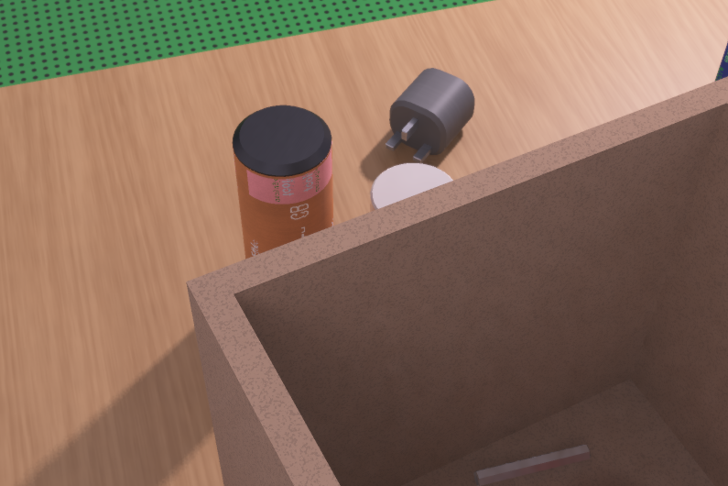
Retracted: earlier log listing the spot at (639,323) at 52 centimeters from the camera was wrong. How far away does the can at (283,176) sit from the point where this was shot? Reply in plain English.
Estimated at 58.1 centimeters.
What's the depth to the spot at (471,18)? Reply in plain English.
The depth is 87.1 centimeters.
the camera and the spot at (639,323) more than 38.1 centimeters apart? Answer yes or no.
yes
